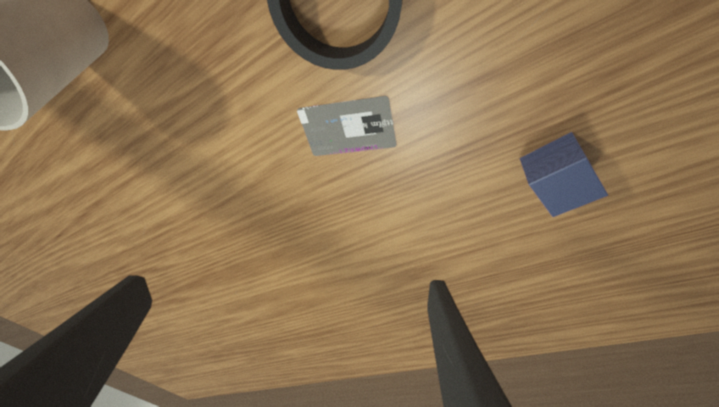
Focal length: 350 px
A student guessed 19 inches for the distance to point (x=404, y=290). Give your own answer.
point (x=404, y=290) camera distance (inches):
20
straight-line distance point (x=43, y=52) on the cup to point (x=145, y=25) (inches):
3
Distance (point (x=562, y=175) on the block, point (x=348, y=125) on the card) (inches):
7
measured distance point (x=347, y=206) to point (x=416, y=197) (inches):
3
